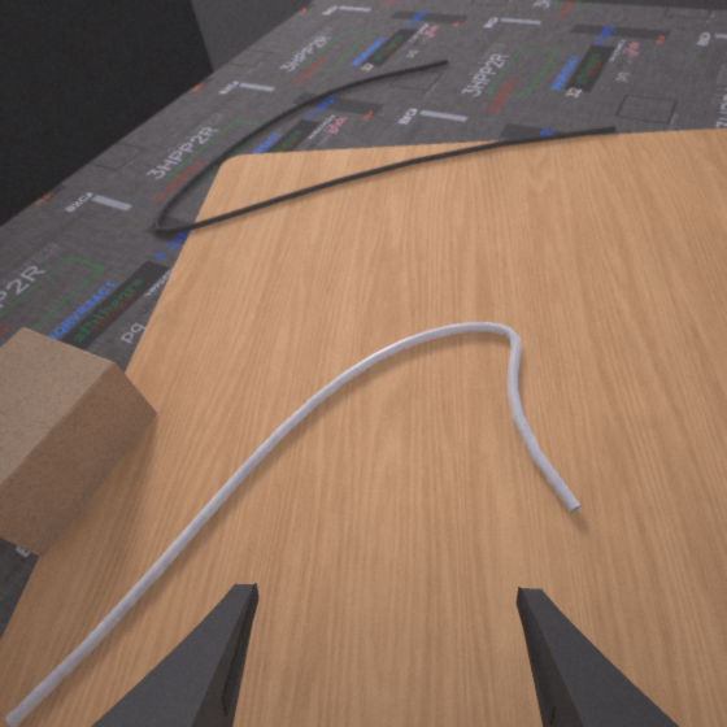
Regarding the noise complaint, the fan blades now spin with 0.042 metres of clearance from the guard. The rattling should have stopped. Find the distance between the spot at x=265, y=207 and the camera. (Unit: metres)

approx. 0.306 metres

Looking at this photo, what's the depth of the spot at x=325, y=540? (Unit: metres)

approx. 0.18 metres

